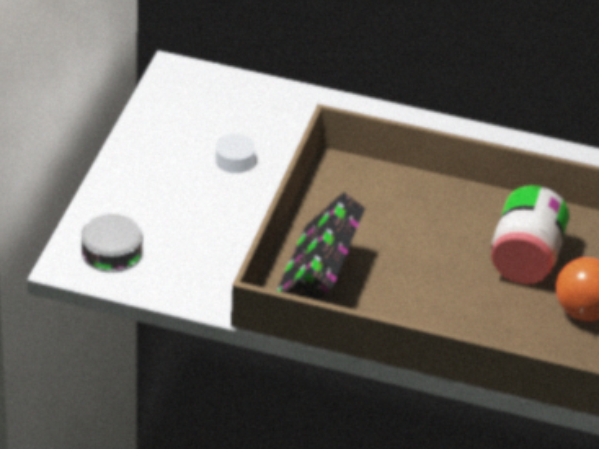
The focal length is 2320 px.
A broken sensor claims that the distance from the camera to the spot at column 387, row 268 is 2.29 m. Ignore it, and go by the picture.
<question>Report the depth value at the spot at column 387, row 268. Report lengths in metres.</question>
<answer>3.17 m</answer>
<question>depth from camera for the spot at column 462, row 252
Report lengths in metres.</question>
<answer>3.2 m</answer>
